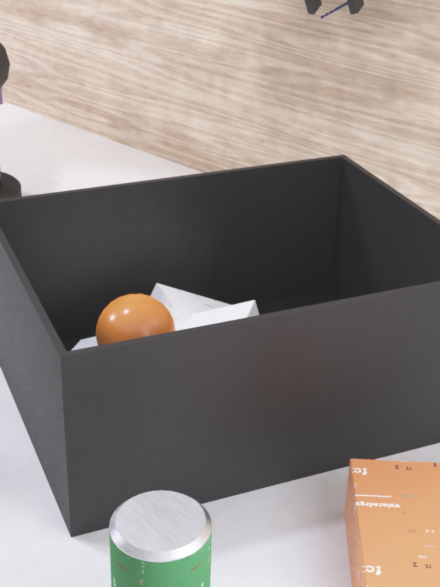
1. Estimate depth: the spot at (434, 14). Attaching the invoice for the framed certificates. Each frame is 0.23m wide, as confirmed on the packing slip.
1.156m
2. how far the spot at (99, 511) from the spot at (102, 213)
0.333m
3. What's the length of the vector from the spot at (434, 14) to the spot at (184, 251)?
0.411m
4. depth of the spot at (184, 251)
1.068m
